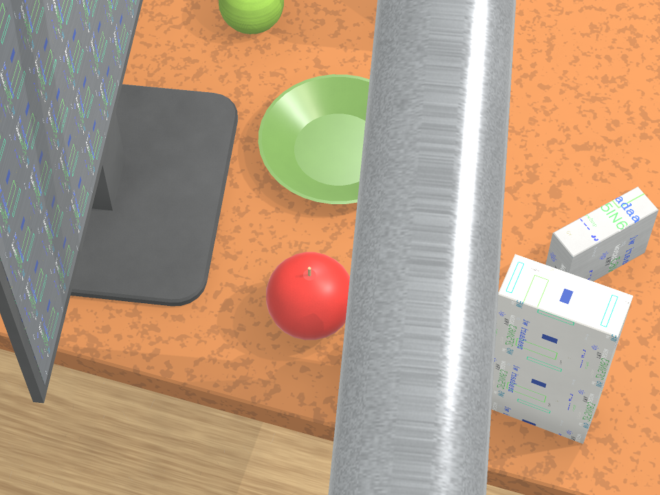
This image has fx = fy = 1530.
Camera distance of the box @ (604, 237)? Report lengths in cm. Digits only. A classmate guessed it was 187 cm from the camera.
122.7
